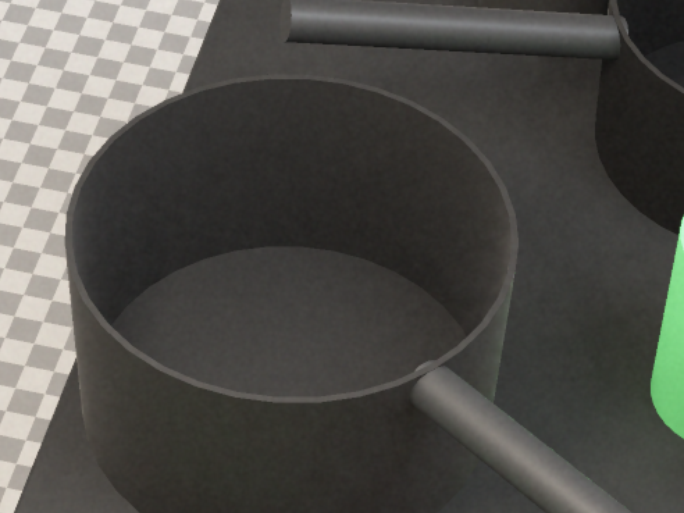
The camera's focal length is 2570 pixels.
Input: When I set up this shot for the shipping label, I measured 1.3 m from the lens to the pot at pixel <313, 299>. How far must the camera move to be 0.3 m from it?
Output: 1 m
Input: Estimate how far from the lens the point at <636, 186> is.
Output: 1.35 m
